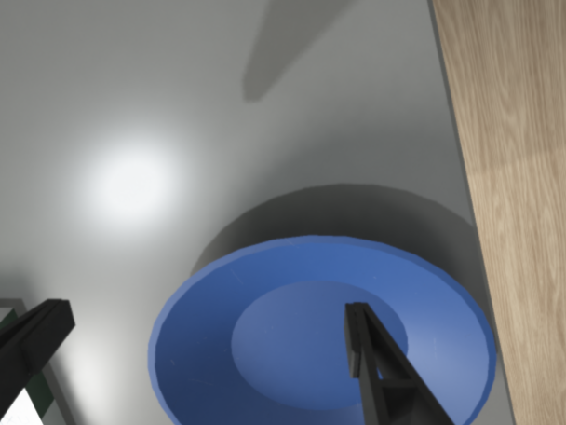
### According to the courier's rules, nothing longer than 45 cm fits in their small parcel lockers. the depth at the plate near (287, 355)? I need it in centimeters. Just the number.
19.4

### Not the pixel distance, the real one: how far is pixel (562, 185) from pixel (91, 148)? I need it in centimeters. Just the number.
129

